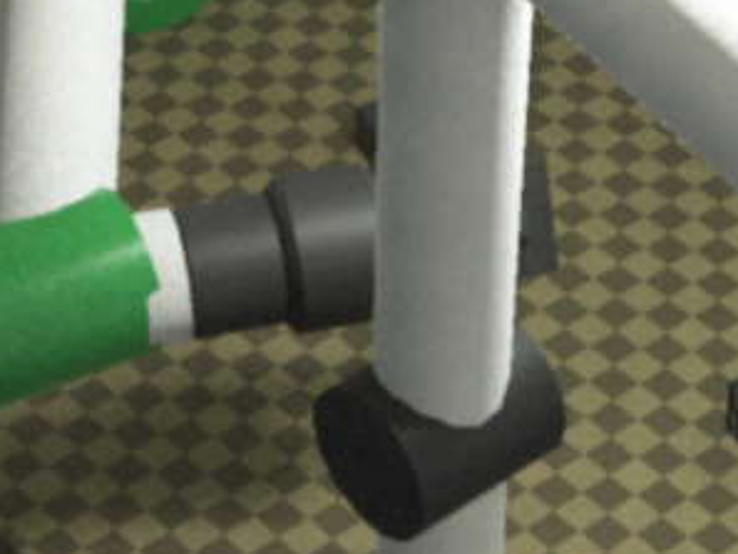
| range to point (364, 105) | 1.94 meters. |
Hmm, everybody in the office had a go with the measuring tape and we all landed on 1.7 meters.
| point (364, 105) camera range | 1.7 meters. |
